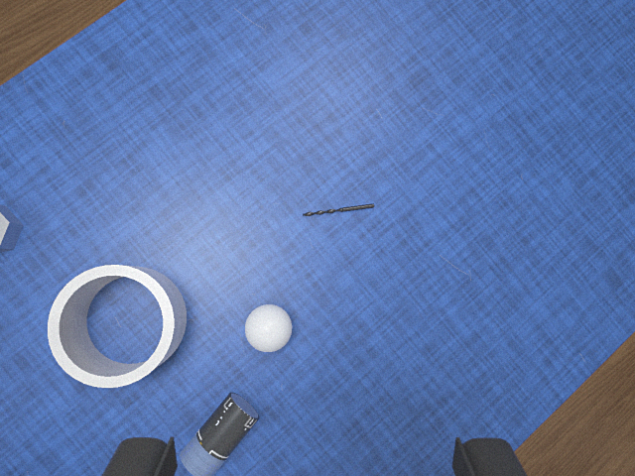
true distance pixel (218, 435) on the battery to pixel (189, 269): 14 cm.
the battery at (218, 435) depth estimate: 33.9 cm.
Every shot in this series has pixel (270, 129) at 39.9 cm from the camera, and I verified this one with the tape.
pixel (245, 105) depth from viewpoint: 39.9 cm.
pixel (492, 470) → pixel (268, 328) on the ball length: 25.9 cm.
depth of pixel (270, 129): 39.9 cm.
